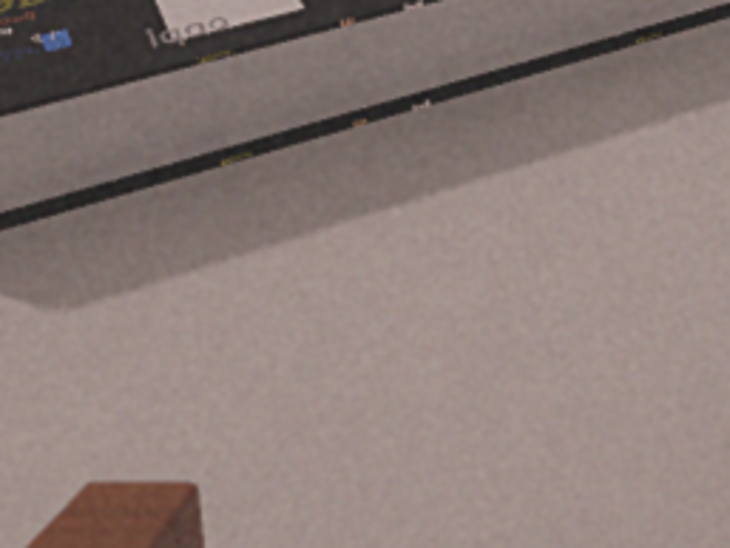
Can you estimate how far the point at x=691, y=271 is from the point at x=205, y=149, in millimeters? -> 62 mm.
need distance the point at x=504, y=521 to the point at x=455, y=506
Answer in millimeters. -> 5 mm.
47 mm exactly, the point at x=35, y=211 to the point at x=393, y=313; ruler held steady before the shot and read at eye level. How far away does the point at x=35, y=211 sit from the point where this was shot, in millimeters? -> 186 mm.
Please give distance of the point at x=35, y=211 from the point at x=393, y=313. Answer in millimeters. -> 47 mm.
